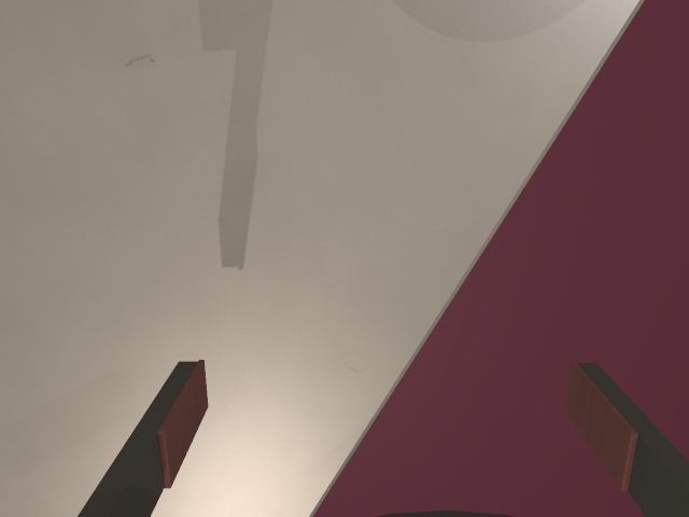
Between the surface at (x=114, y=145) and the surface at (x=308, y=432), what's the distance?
107 mm
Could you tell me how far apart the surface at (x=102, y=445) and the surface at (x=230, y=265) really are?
78 mm
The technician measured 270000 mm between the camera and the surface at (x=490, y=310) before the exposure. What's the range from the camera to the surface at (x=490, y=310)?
It looks closer to 1058 mm, so I'd double-check that 270000 mm.
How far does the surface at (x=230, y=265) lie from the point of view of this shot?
158 mm
